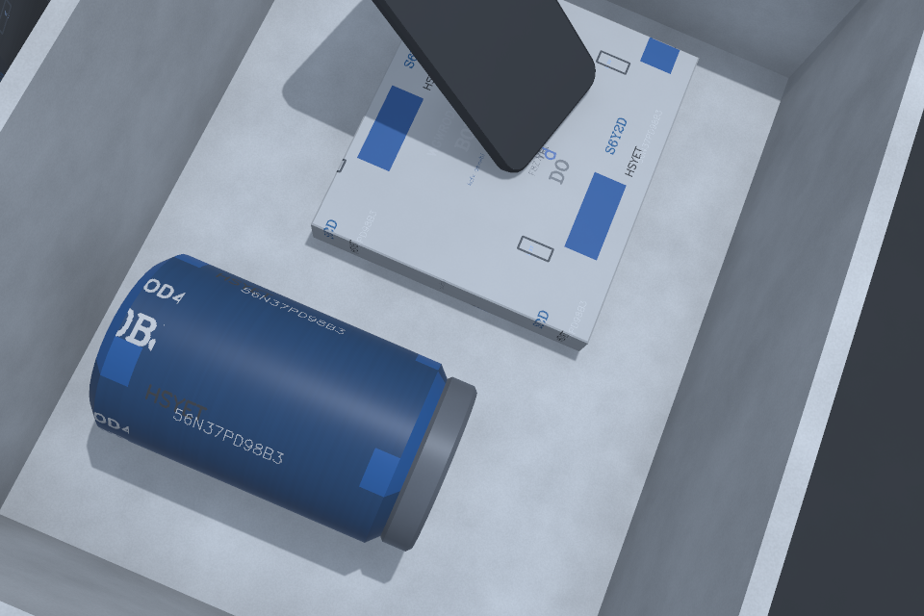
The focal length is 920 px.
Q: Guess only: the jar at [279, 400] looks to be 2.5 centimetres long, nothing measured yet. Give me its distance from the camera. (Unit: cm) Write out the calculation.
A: Actual span ~ 15.0 cm
Opposite edges: (109, 327), (447, 472)
Span in the image = sqrt((447 - 109)**2 + (472 - 327)**2) = 368 px
Distance = focal length * actual span / span in the image = 920 * 15.0 / 368 = 37.5 cm
